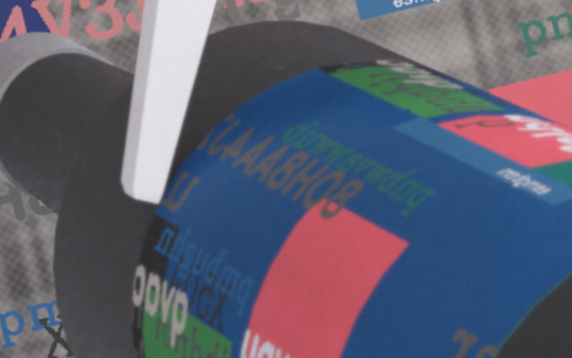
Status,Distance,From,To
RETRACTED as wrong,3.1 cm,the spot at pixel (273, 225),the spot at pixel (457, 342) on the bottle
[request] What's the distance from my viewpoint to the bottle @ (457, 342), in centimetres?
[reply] about 50 cm
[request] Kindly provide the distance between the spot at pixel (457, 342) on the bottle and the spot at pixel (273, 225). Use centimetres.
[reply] about 6.3 cm
